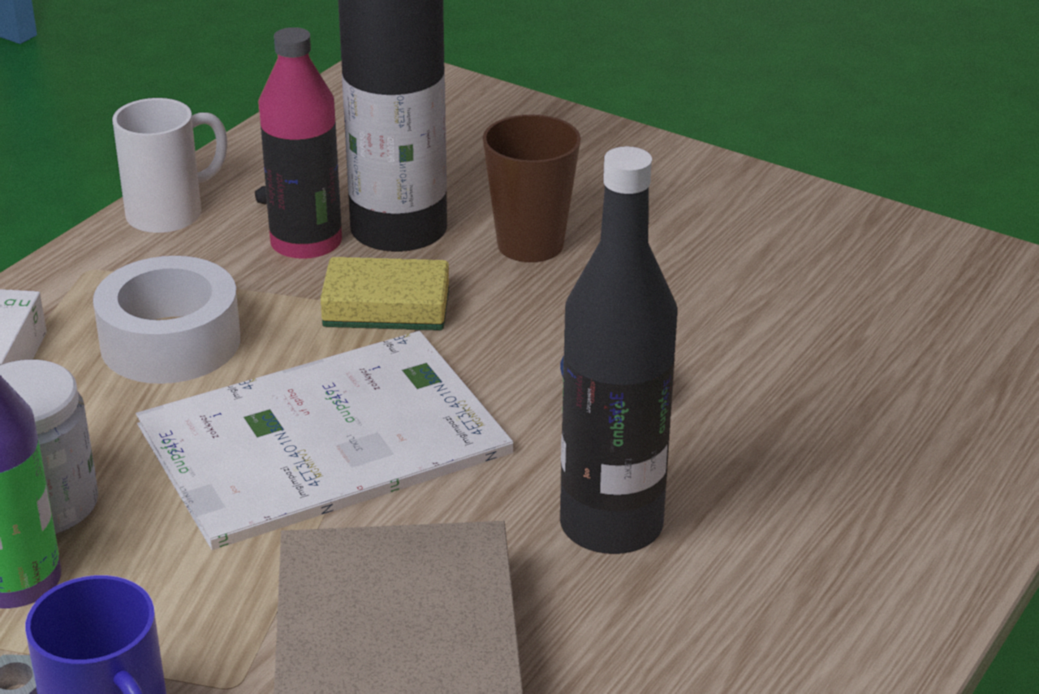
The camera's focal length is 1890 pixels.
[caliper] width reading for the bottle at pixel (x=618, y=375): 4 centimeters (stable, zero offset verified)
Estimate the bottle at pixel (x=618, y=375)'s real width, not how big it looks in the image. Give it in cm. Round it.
Using the given value, 4 centimeters.
